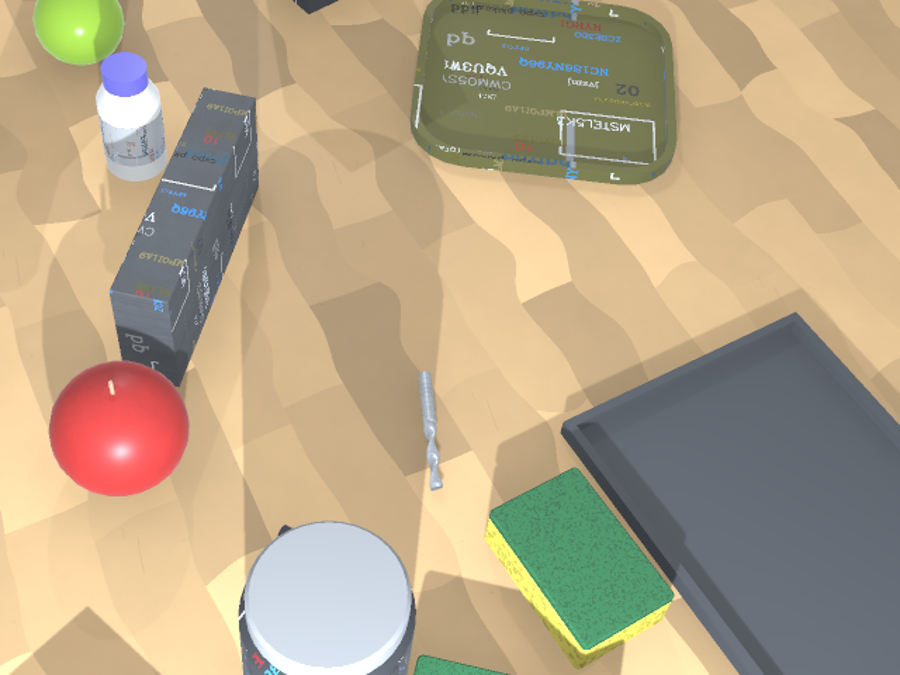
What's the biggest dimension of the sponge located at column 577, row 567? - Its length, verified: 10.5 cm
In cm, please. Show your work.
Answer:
Actual size = 10.5 cm (your figure)
So the length is 10.5 cm.
